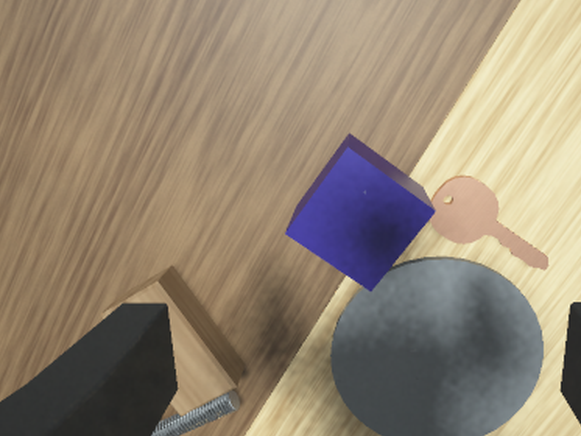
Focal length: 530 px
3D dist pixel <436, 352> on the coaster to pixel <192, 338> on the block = 0.11 metres.
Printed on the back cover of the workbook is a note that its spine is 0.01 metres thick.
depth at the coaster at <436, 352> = 0.23 metres.
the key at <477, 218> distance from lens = 0.21 metres.
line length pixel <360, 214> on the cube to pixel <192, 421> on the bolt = 0.13 metres.
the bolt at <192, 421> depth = 0.25 metres.
